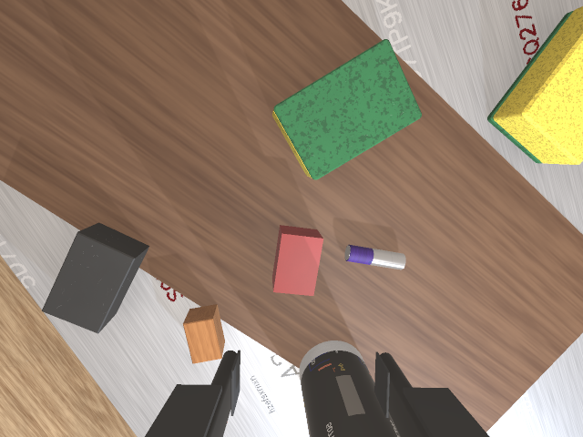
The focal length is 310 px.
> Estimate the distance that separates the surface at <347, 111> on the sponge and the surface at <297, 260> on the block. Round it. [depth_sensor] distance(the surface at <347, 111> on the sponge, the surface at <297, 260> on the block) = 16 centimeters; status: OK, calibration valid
16 centimeters
